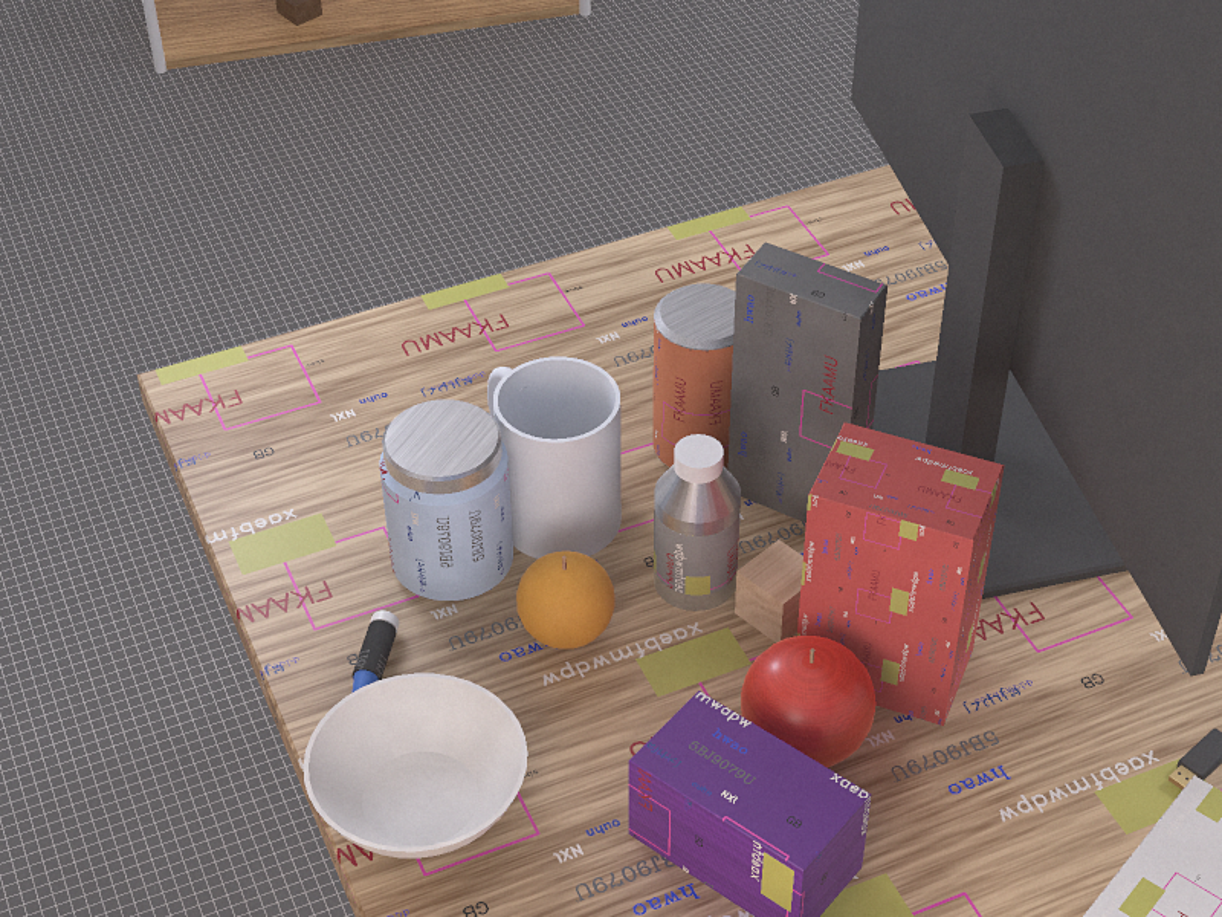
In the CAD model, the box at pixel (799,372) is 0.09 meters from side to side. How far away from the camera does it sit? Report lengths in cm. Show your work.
Real span = 9.0 cm (as stated)
Edges: (732, 377), (876, 392)
Span in pixels = sqrt((876 - 732)**2 + (392 - 377)**2) = 145 px
Focal length ~ 2070 px
Distance from the camera = focal length * real span / span in pixels = 2070 * 9.0 / 145 = 128.5 cm
